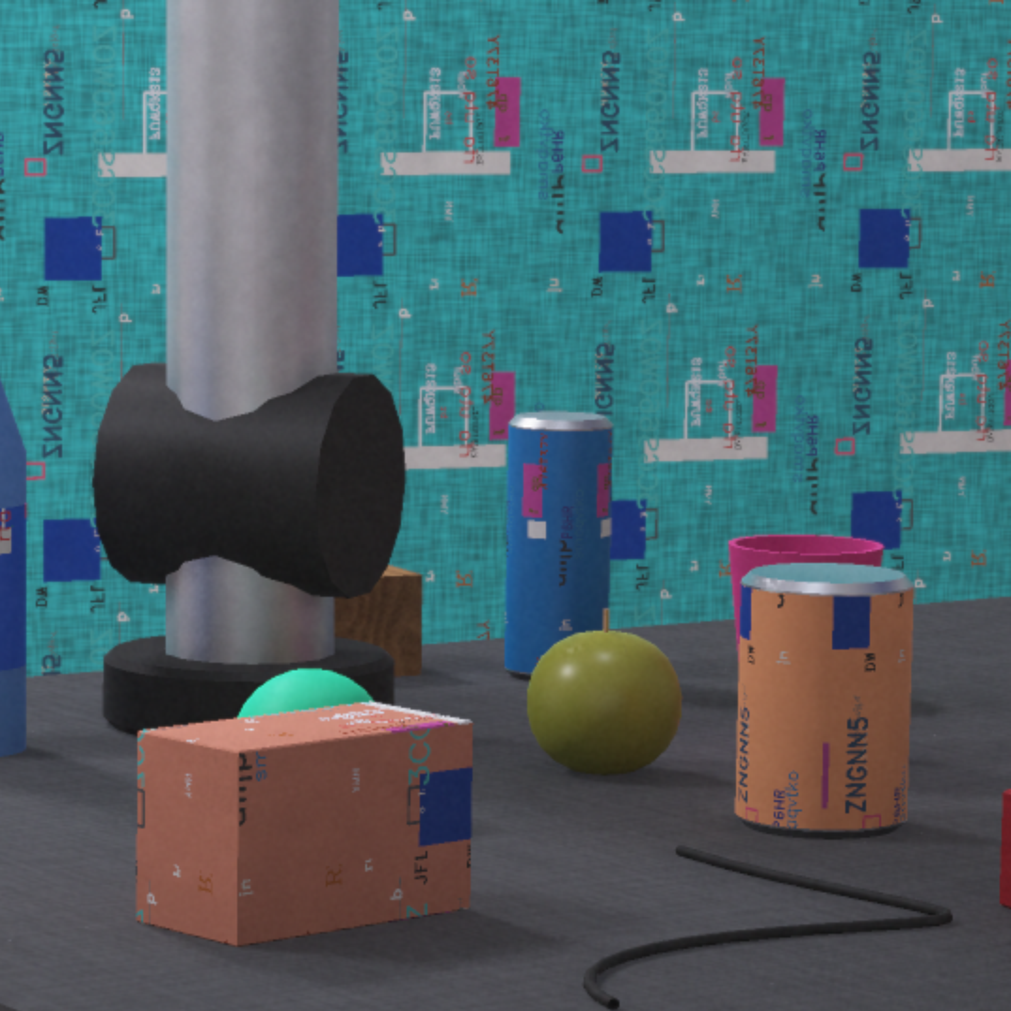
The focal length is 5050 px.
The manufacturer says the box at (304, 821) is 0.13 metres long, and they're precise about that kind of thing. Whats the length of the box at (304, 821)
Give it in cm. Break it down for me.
Real size = 13.0 cm, as given
So the length is 13.0 cm.
